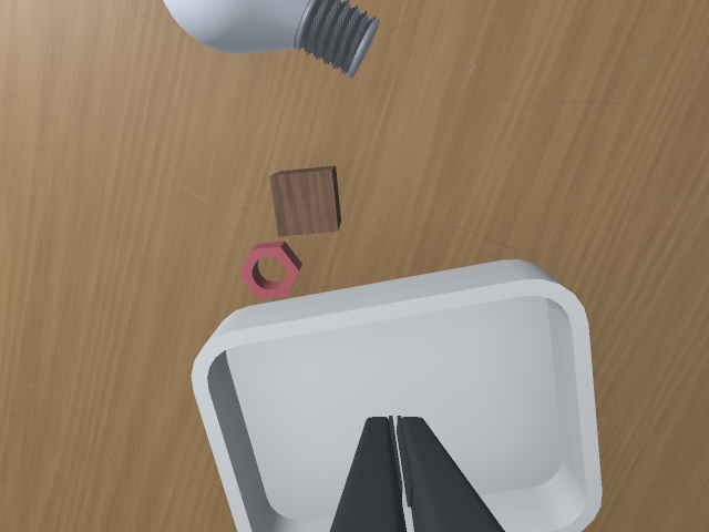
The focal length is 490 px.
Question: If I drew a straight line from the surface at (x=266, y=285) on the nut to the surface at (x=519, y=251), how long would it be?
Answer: approximately 129mm

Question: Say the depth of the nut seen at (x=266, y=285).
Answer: approximately 250mm

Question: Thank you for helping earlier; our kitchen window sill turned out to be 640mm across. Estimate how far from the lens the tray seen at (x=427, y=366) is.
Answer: approximately 265mm

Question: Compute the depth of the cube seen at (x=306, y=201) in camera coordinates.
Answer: approximately 219mm

